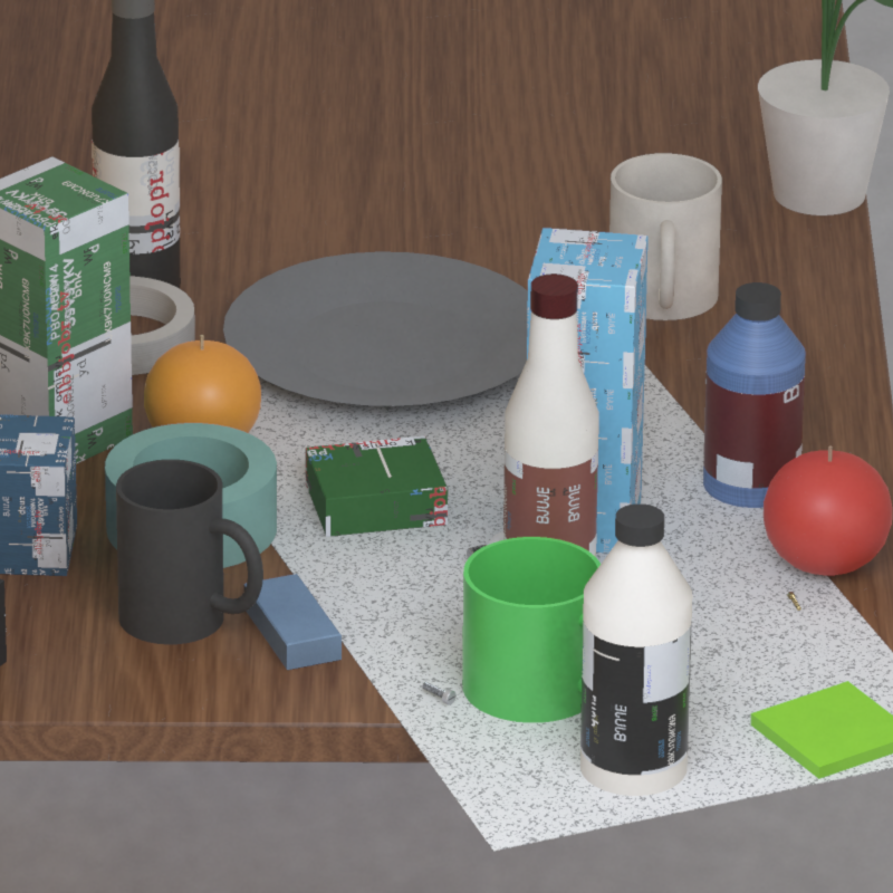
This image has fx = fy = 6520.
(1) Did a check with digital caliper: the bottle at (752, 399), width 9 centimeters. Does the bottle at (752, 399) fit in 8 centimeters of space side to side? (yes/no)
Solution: no
